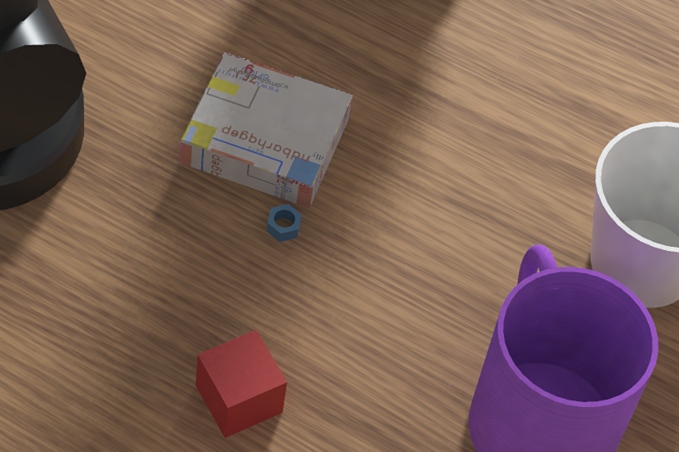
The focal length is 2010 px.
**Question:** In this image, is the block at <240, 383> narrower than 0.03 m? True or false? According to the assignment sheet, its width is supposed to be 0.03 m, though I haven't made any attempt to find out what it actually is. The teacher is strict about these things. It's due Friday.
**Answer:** false

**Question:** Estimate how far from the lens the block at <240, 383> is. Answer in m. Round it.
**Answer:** roughly 1.13 m

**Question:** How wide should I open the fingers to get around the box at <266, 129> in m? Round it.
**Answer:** roughly 0.09 m

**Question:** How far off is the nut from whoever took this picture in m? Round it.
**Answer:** roughly 1.24 m

